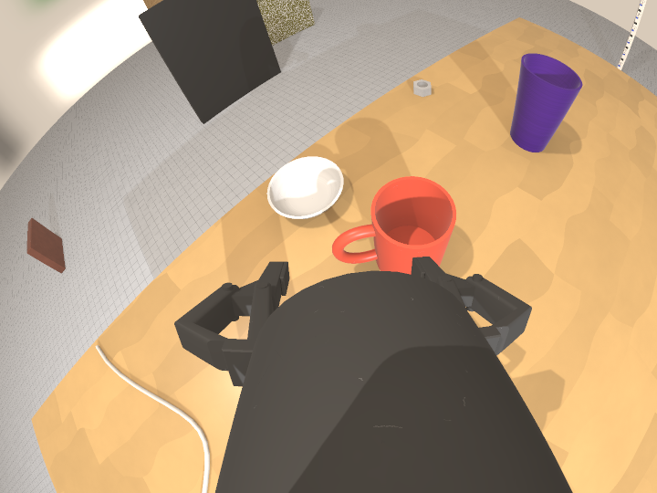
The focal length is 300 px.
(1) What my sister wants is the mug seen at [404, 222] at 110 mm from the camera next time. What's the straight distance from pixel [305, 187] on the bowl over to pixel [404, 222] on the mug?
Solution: ~123 mm
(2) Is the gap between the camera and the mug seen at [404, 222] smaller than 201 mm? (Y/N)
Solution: N
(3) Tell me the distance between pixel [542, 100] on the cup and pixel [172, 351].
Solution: ~486 mm
